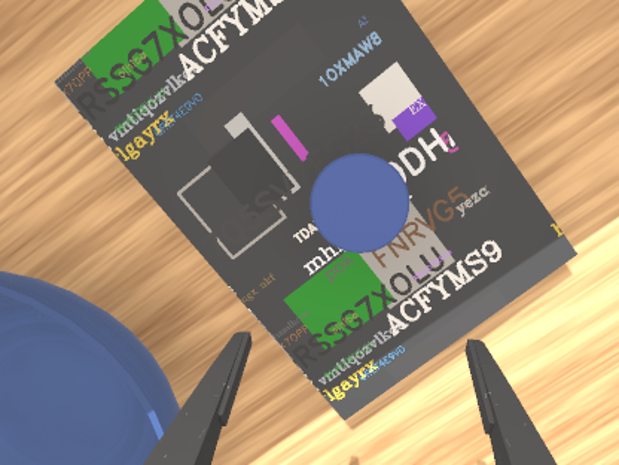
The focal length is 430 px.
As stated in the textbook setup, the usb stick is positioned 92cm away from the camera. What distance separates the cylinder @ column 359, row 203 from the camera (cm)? Around 17.6cm
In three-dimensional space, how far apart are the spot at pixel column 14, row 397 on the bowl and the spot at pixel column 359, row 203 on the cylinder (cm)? Around 22.7cm
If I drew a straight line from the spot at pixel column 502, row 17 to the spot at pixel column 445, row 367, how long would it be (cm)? Around 18.4cm
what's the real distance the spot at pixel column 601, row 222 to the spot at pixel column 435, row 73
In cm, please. Around 11.8cm
